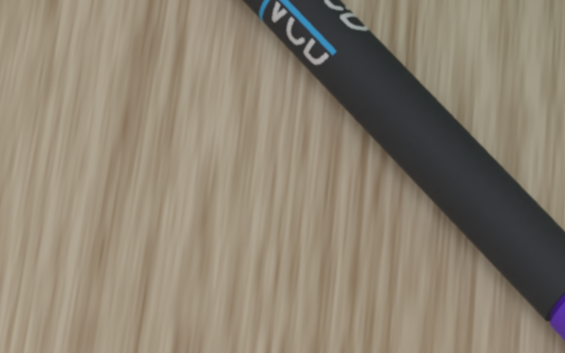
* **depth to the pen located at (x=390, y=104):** 28 cm
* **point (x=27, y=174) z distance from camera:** 28.6 cm
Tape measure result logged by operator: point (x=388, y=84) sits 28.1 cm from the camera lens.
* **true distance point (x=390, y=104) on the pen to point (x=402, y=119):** 0.3 cm
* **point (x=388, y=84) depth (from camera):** 28.1 cm
